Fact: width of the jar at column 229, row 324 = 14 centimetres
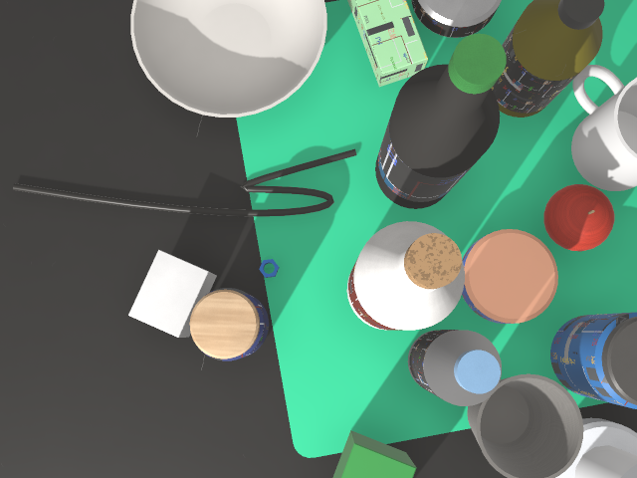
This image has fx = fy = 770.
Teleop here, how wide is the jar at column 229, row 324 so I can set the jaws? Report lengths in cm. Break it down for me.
Real size = 14.0 cm (from the question)
Answer: 14.0 cm
